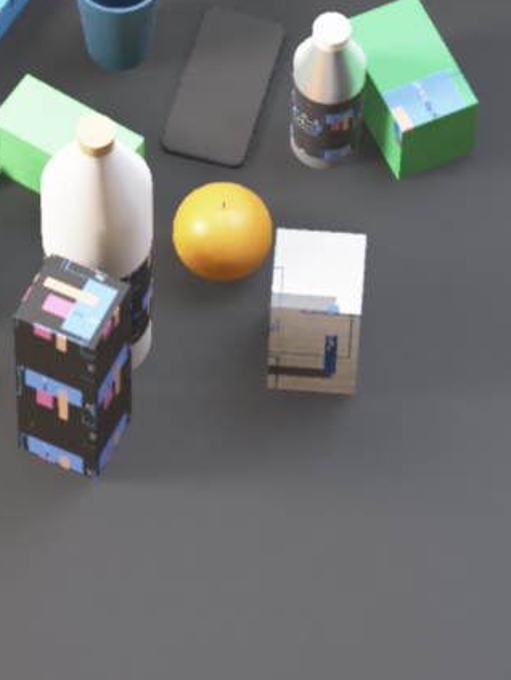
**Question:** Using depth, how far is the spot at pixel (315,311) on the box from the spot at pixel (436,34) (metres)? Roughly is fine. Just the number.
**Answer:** 0.3

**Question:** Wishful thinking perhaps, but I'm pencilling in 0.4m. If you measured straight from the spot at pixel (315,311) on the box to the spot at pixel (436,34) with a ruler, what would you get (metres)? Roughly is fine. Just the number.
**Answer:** 0.3

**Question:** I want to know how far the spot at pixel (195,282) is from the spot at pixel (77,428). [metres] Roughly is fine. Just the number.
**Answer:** 0.2

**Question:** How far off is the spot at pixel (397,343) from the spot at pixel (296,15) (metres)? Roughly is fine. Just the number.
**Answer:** 0.3

